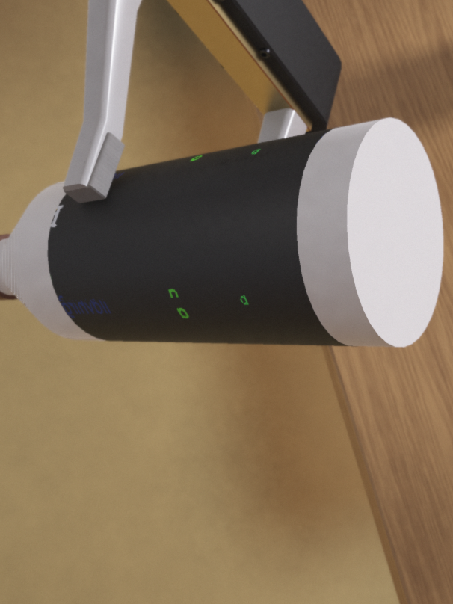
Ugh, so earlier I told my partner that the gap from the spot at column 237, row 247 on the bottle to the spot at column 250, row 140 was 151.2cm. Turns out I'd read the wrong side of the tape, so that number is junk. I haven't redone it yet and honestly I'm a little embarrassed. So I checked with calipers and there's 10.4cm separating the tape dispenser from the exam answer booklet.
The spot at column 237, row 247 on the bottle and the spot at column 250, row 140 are 144.1cm apart.
